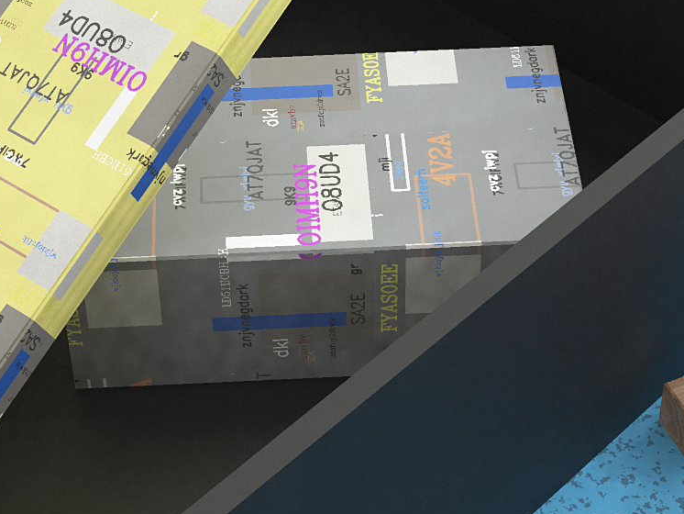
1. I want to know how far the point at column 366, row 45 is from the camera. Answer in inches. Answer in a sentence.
The point at column 366, row 45 is at a depth of 32.5 inches.
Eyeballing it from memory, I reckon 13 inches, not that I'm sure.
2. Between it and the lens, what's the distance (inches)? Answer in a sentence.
The camera is separated from the point at column 366, row 45 by 32.5 inches.
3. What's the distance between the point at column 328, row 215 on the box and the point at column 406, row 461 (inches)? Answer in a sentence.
Measured point to point, the point at column 328, row 215 on the box and the point at column 406, row 461 are 4.7 inches apart.
